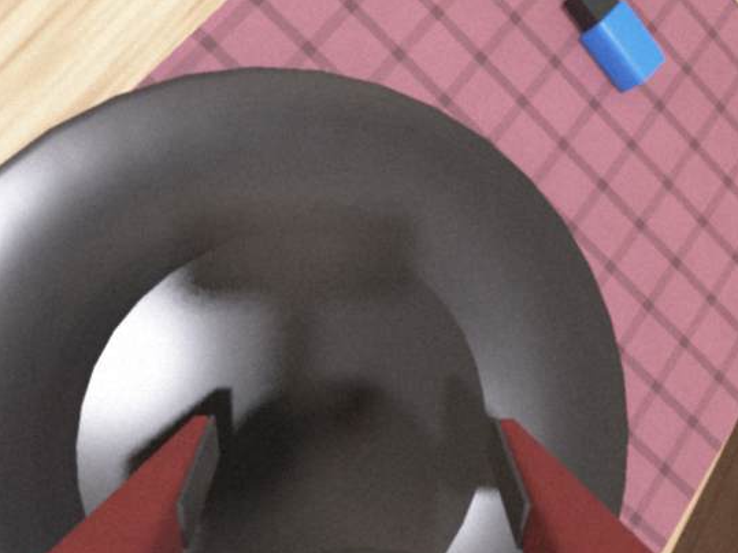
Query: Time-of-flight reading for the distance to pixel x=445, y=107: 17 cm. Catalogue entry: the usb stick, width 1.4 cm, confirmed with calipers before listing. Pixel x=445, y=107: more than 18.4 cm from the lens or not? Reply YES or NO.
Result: NO
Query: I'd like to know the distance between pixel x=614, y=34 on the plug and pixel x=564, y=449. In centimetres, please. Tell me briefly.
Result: Straight line: 13.3 cm.
